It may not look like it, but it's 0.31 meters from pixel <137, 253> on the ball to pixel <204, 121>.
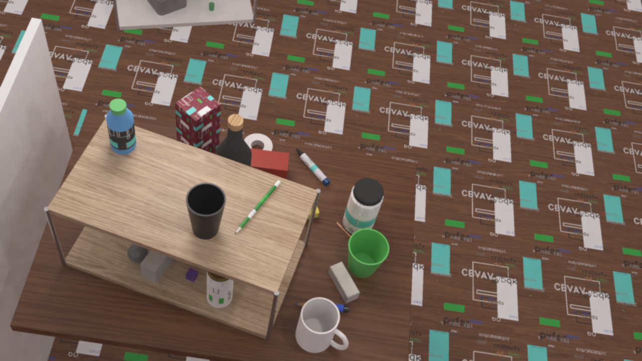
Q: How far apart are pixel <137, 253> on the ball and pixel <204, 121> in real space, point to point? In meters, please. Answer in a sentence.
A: It's 0.31 meters, as stated.
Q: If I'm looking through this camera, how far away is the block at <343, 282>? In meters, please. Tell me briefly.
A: 1.62 meters from the camera.
